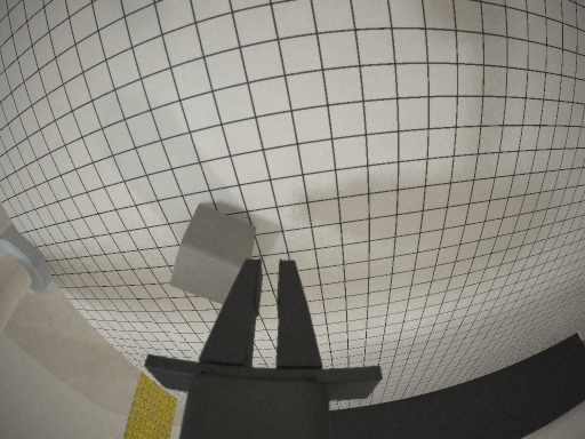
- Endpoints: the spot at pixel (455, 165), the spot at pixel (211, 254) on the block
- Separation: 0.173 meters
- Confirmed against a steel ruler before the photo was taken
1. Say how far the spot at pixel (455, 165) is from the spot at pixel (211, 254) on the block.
0.173 meters
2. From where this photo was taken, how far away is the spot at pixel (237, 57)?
around 0.135 meters
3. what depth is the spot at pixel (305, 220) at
around 0.199 meters
